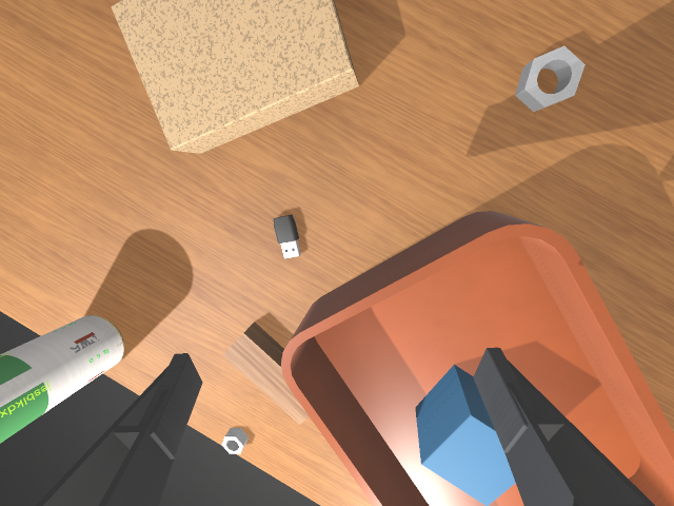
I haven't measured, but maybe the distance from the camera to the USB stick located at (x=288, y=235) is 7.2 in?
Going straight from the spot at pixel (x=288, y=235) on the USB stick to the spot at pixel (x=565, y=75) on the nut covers 7.4 in.
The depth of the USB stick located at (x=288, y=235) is 8.4 in.
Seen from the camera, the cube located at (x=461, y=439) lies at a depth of 7.1 in.
